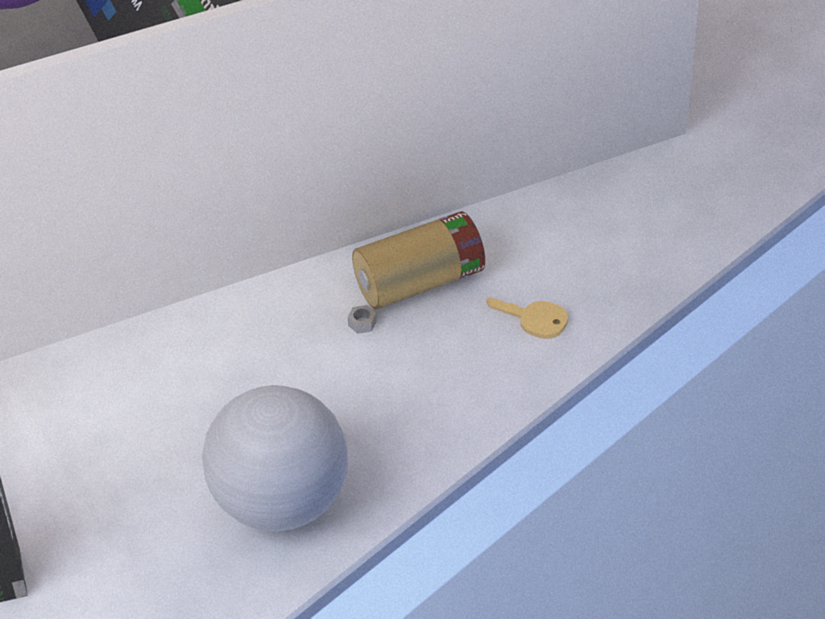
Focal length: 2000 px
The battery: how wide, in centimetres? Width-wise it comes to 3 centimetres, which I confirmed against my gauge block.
3 centimetres
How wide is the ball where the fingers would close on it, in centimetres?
6 centimetres
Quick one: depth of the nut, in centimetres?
95 centimetres
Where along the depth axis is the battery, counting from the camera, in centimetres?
94 centimetres
